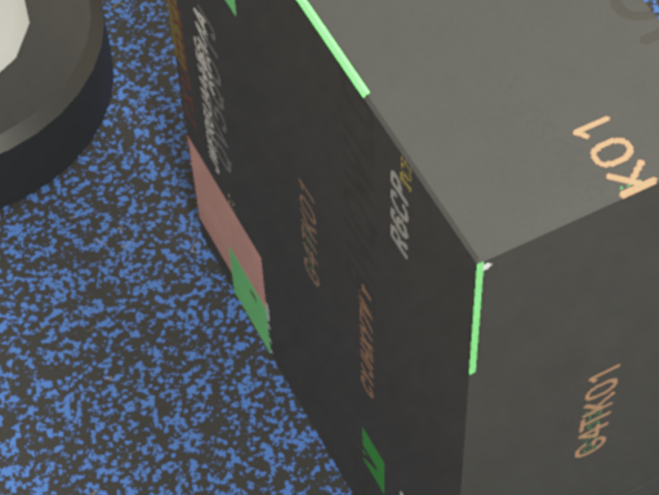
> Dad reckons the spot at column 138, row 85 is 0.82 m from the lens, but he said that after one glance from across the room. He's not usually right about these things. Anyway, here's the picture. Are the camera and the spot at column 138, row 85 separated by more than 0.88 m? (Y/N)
N
